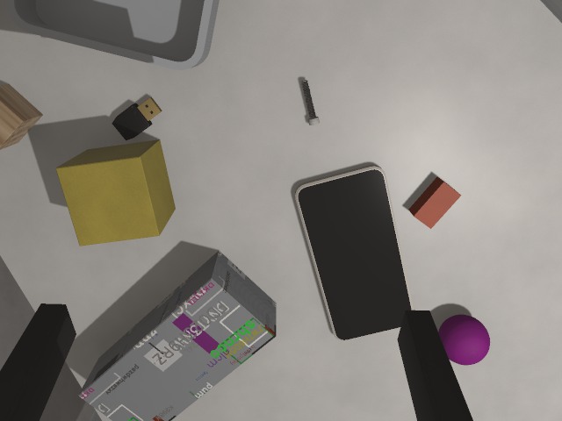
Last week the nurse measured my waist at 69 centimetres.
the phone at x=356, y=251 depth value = 37 centimetres
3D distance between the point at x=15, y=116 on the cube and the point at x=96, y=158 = 6 centimetres
